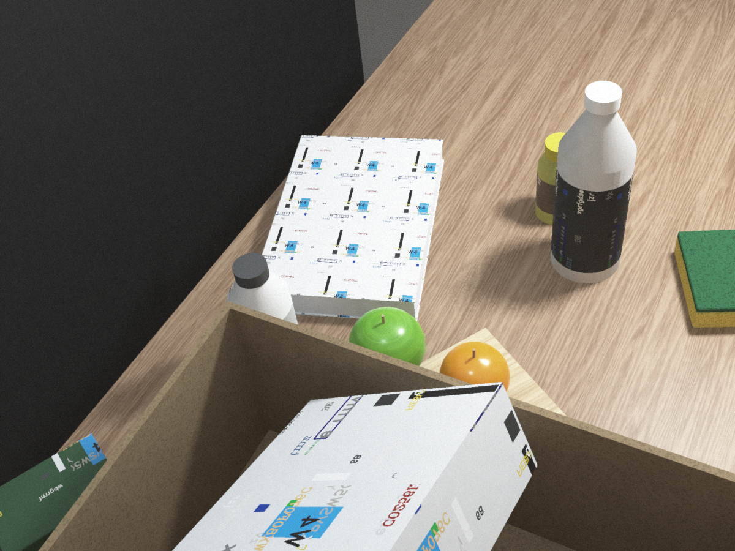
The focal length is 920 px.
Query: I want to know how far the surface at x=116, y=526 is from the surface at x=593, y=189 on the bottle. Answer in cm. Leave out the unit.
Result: 48
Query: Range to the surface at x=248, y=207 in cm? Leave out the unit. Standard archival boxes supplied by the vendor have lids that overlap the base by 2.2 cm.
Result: 148
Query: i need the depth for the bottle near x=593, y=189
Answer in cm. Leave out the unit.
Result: 80.7
